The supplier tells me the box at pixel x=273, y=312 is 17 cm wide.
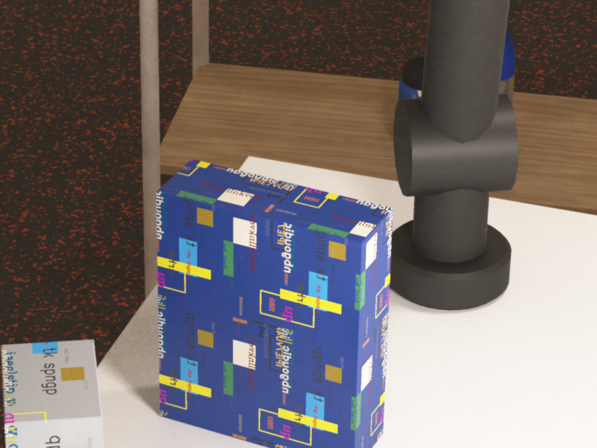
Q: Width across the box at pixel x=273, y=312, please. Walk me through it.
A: True span ≈ 17.0 cm (your figure)
No estimate is needed, so the answer is 17.0 cm.
